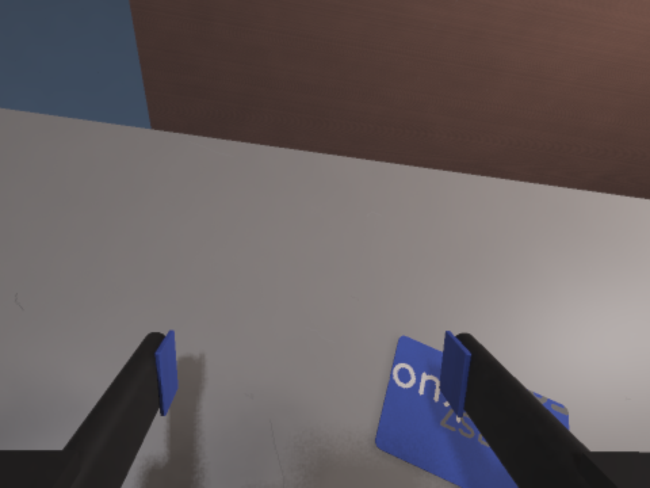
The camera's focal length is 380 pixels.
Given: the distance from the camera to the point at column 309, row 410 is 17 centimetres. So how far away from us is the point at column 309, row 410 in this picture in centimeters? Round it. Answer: 17 centimetres.
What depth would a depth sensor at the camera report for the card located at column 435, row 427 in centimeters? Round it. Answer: Roughly 18 centimetres.
